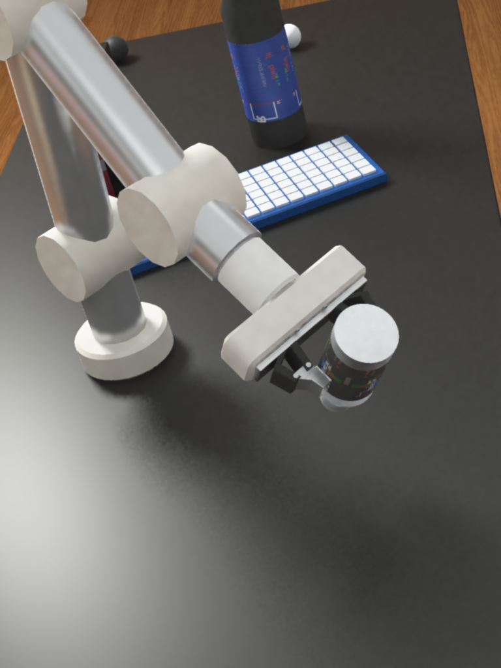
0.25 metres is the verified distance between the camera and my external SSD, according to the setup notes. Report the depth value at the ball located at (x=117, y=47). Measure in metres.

Its depth is about 2.08 metres.

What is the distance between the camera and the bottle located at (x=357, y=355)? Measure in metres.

That's 1.04 metres.

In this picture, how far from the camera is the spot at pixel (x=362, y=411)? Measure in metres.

1.25 metres from the camera.

